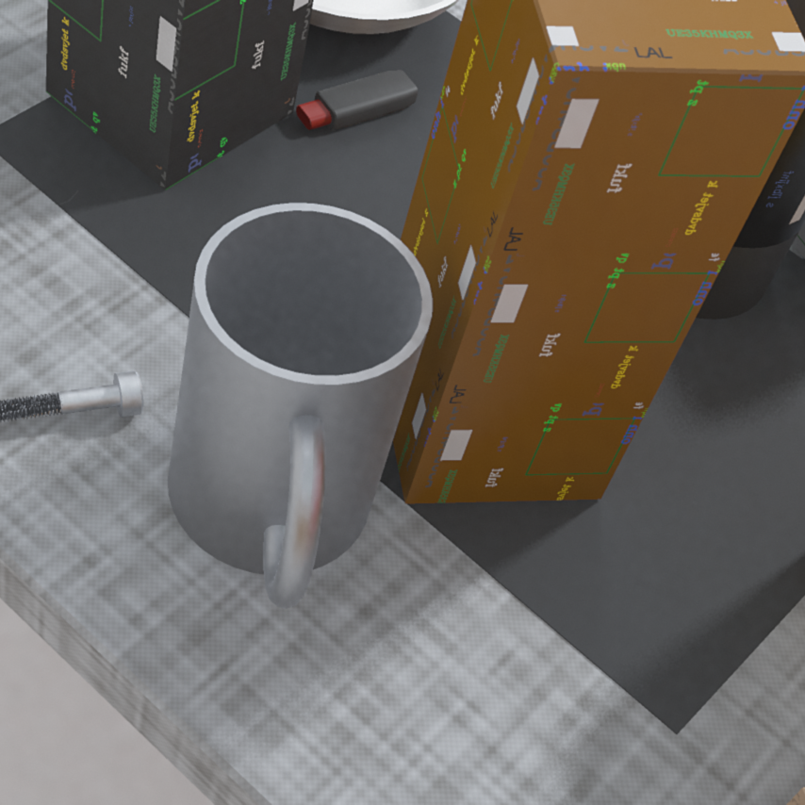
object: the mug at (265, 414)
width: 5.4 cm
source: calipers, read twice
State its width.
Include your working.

Real size ≈ 5.4 cm (from the question)
No estimate is needed, so the answer is 5.4 cm.
